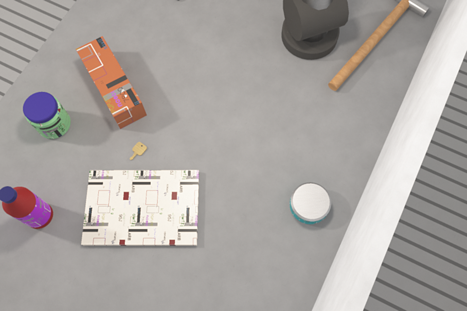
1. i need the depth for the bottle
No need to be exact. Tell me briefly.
It's roughly 94 centimetres from the lens.
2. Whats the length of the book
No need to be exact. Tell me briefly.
Somewhere around 24 centimetres.
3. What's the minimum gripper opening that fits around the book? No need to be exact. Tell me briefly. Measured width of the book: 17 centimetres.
17 centimetres, going by the figure you gave.
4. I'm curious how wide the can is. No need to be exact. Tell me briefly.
9 centimetres wide.
